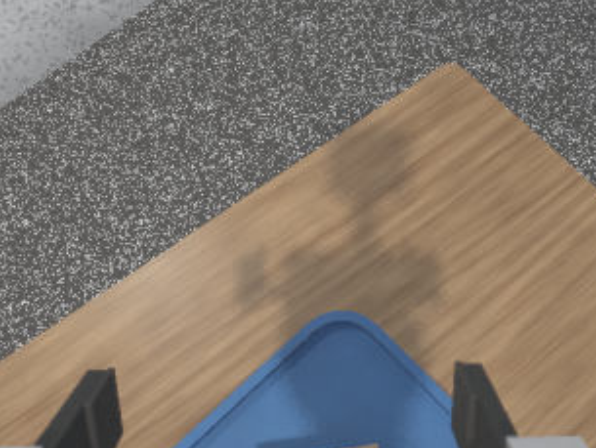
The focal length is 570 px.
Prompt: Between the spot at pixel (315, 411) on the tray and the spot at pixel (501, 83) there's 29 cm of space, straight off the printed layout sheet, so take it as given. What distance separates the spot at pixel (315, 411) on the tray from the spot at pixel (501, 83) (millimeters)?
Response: 290

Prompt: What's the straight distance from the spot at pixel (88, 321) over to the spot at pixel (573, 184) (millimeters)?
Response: 355

